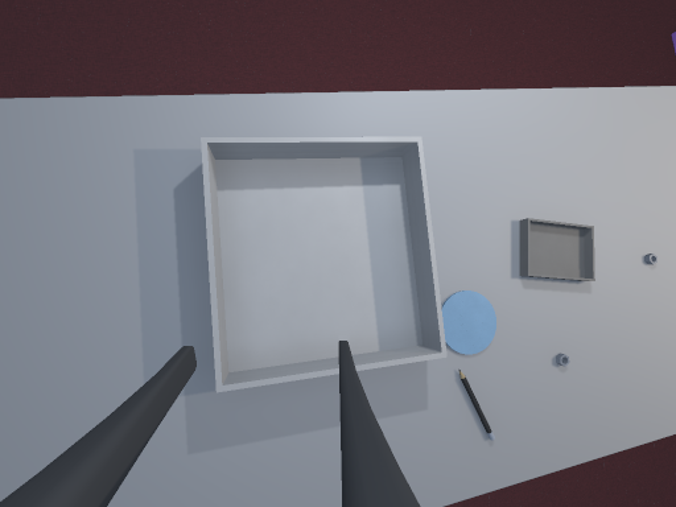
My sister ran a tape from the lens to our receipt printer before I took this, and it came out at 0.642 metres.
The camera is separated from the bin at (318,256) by 0.434 metres.
